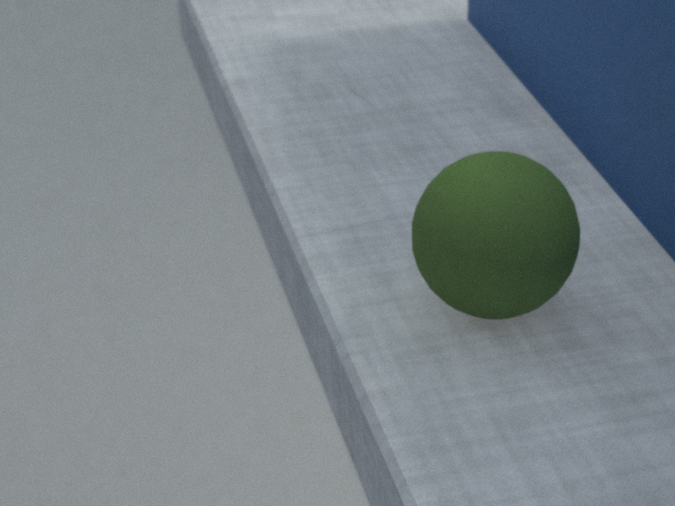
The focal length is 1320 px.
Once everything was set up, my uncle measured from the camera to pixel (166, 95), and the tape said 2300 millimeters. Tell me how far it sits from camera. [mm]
2300 millimeters
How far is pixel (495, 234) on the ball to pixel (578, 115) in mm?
about 96 millimeters
